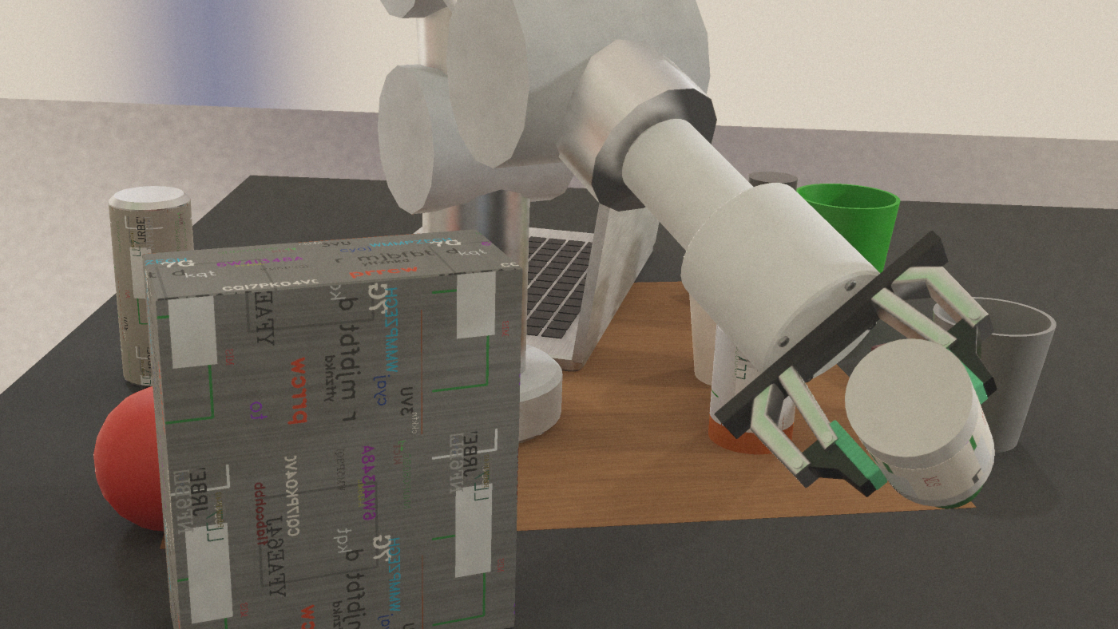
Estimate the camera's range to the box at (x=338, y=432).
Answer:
Approximately 55.7cm.
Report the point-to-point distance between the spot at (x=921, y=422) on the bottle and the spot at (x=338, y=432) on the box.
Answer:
Approximately 25cm.
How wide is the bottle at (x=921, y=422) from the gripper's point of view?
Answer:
Approximately 4.2cm.
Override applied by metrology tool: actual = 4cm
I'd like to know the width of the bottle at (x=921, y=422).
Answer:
4cm.
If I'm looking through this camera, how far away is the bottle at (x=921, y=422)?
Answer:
Approximately 42.2cm.
